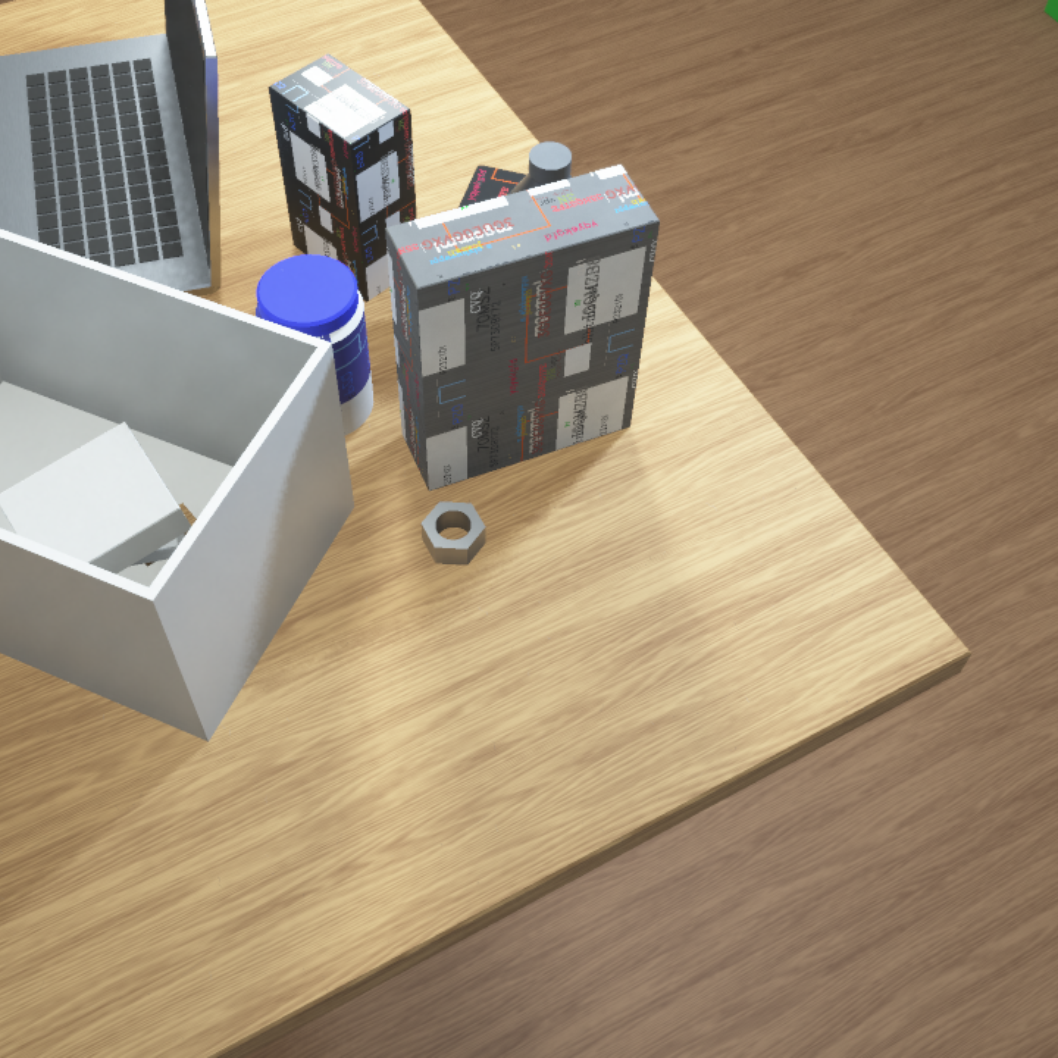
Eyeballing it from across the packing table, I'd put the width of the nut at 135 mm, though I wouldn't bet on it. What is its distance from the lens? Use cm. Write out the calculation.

Physical size: about 4.2 cm
Edges: (422, 533), (484, 533)
Size in pixels = 484 - 422 = 62 px
Focal length: about 1320 px
Depth = focal length * physical size / size in pixels = 1320 * 4.2 / 62 = 89.4 cm
